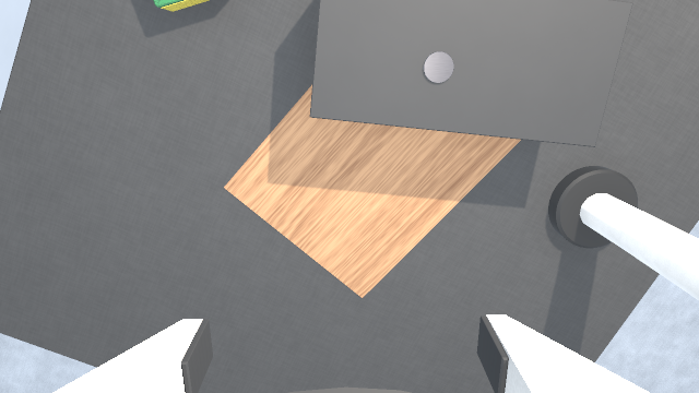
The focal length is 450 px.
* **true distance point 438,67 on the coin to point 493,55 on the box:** 4.5 centimeters
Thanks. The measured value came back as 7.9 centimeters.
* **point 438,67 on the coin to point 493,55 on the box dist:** 7.9 centimeters
